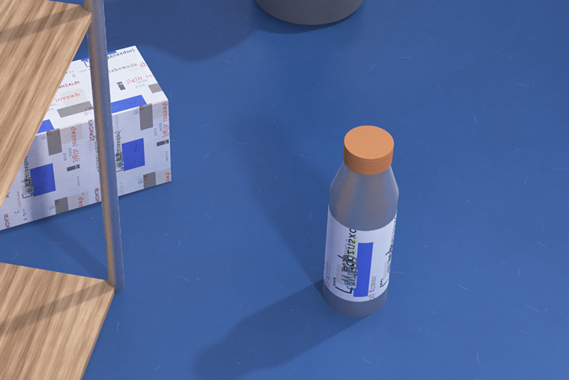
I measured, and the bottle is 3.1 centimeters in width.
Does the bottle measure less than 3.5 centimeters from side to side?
Yes.

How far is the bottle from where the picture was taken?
Roughly 63.6 centimeters.

